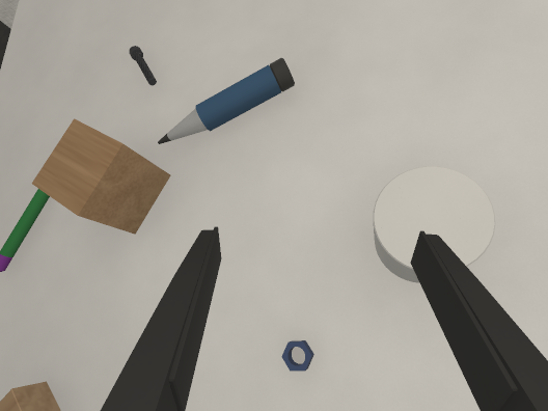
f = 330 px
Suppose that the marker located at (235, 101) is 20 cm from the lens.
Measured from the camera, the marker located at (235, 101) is 20 cm away.
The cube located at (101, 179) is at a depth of 17 cm.
